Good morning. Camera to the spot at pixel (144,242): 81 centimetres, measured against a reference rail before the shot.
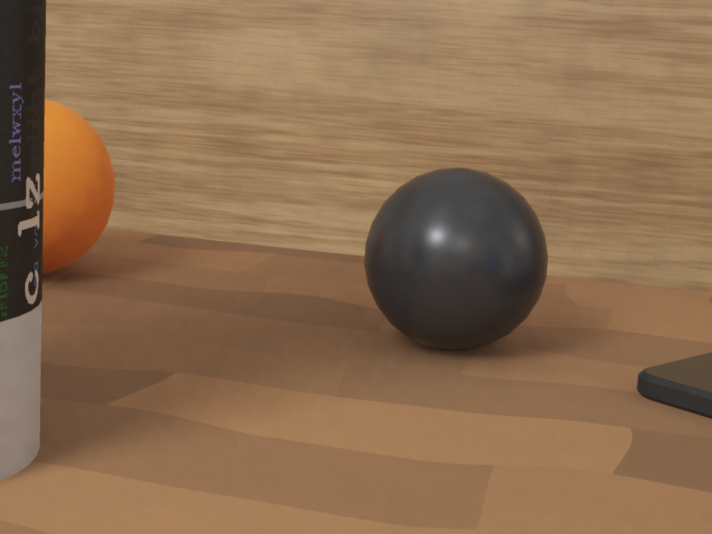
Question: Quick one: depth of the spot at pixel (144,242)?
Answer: 81 centimetres

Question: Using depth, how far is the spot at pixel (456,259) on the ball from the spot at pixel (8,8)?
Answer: Approximately 24 centimetres

